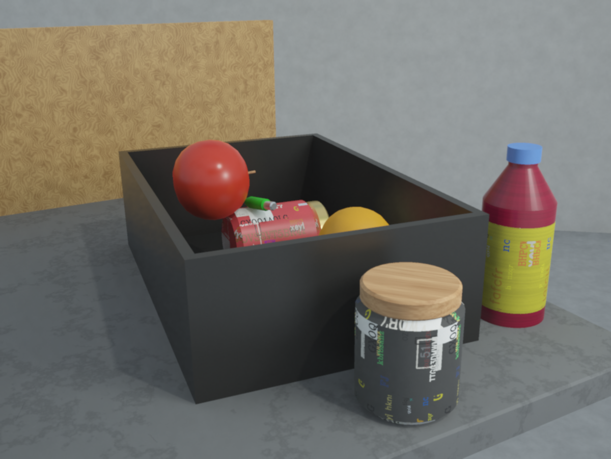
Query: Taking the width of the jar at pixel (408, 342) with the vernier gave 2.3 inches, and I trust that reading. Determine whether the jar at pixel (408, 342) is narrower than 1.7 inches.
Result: No
